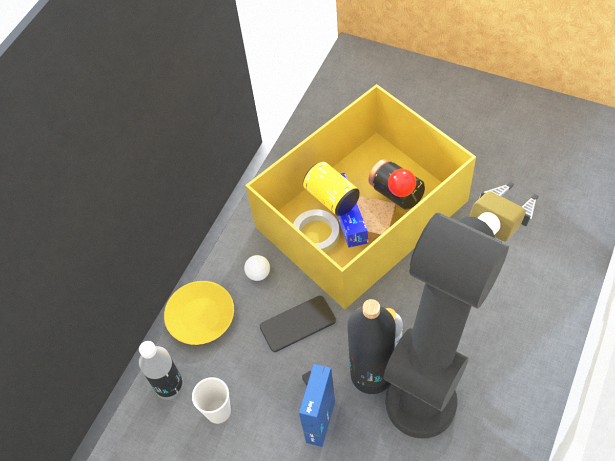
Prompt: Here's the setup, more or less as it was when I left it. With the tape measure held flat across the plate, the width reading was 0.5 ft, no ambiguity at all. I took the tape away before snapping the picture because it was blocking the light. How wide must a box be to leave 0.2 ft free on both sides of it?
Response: That comes to 0.9 ft.

